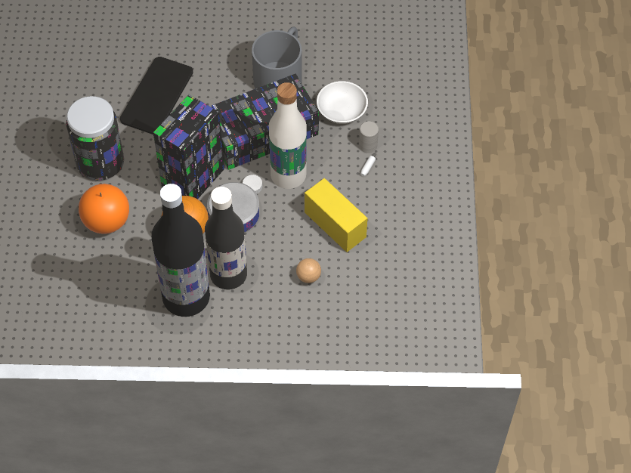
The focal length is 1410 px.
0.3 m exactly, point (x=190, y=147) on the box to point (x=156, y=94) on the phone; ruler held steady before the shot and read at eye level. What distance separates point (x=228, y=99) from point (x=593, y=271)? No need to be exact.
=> 1.4 m
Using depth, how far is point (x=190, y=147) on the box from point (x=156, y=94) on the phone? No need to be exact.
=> 0.3 m
